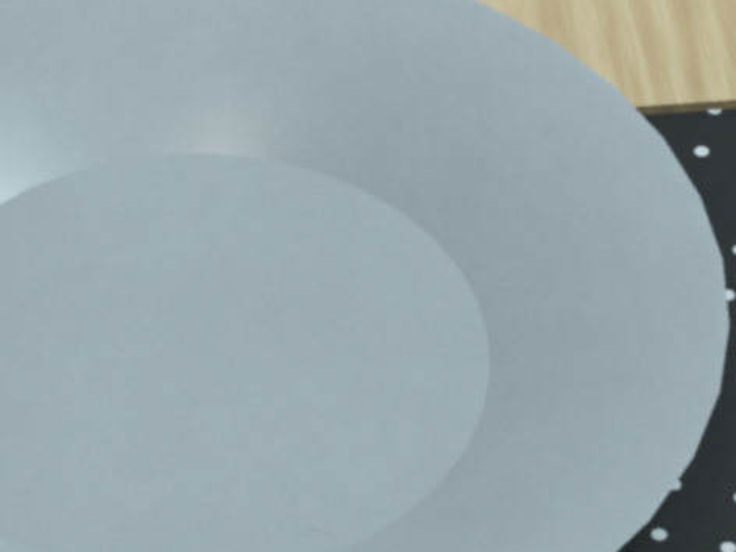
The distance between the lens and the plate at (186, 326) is 692 millimeters.
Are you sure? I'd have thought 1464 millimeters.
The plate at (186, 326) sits 692 millimeters from the camera.
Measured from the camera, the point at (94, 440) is 675 millimeters away.
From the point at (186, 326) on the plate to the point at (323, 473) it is 37 millimeters.
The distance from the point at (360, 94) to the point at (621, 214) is 50 millimeters.
